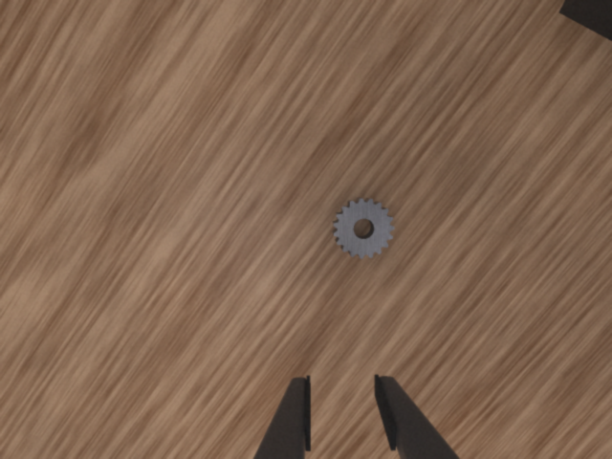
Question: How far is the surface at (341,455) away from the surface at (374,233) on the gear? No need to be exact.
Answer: 15 cm

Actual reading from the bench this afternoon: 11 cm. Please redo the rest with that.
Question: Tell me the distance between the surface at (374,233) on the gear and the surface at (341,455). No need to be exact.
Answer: 11 cm

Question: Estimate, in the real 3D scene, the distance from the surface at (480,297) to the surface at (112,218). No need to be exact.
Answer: 17 cm

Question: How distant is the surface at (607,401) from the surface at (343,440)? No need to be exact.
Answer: 13 cm

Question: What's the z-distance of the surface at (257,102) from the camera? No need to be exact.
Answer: 13 cm

